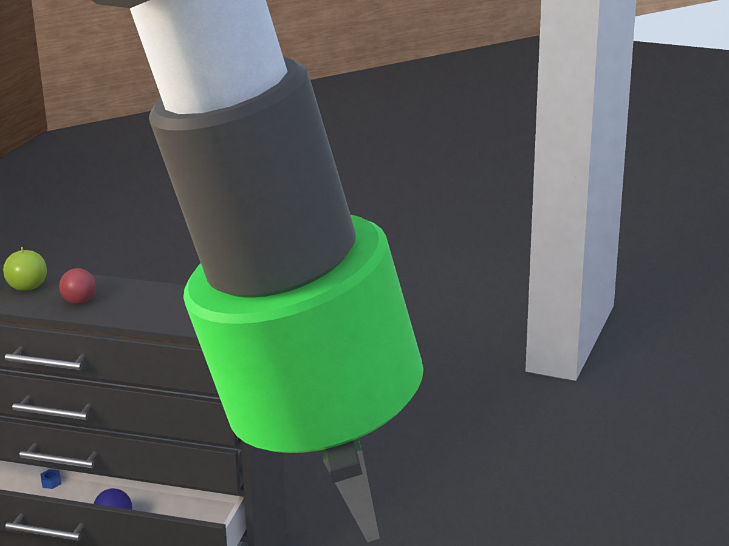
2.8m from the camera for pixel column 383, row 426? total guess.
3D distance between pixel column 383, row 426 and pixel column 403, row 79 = 2.13m
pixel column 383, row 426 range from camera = 2.711m
